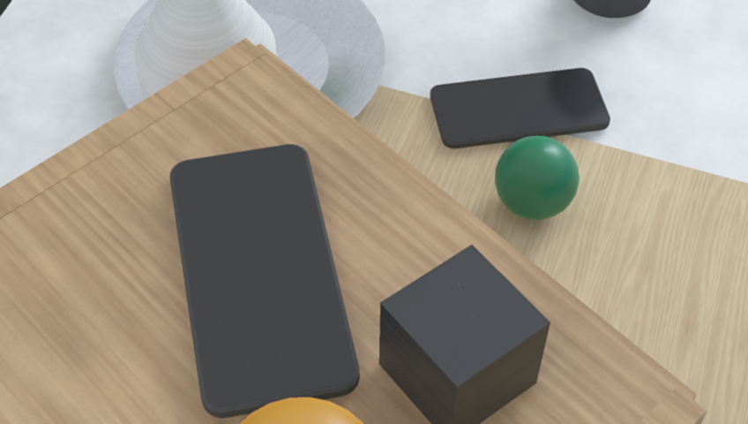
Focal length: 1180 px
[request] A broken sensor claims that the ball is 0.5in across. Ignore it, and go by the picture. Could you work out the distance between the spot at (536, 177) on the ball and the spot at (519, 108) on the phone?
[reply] 5.1in
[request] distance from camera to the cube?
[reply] 18.6in
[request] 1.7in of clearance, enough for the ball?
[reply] no
